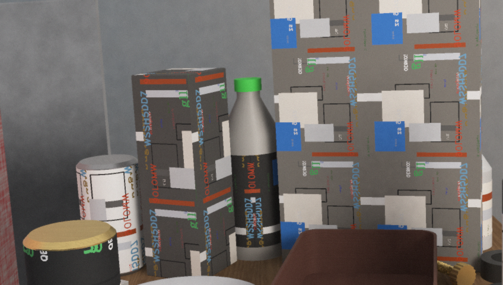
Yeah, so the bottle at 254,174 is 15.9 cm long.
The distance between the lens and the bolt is 58.9 cm.
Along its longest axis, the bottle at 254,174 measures 15.9 cm.
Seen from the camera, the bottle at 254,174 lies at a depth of 67.7 cm.
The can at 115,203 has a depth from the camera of 65.4 cm.
